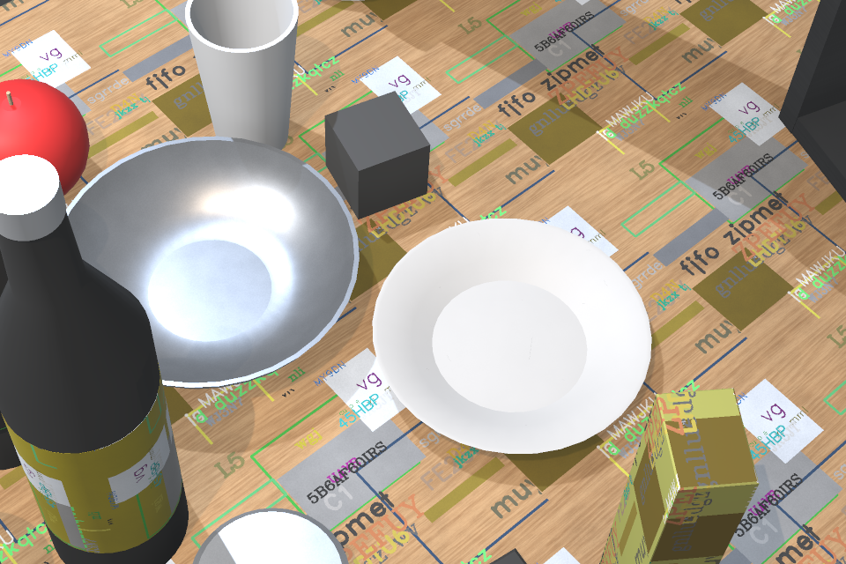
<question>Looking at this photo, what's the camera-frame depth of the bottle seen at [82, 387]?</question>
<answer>Looks like 0.644 m.</answer>
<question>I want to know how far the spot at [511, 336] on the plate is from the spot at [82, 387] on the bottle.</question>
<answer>0.325 m or so.</answer>
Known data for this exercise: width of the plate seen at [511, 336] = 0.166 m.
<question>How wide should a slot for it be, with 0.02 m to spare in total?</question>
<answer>It works out to 0.186 m.</answer>
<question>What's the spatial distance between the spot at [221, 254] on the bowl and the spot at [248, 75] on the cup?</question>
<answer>It comes to 0.114 m.</answer>
